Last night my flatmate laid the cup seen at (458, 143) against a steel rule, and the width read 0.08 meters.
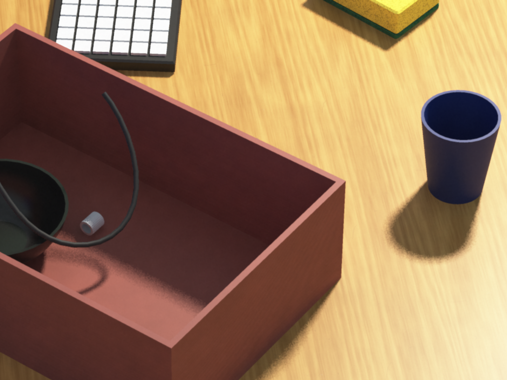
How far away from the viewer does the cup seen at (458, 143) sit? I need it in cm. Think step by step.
True size ≈ 8.0 cm (your figure)
Endpoints: (423, 137), (491, 155)
Size in pixels = sqrt((491 - 423)^2 + (155 - 137)^2) = 70 px
Focal length ≈ 2750 px
Distance = focal length * true size / size in pixels = 2750 * 8.0 / 70 = 314.3 cm
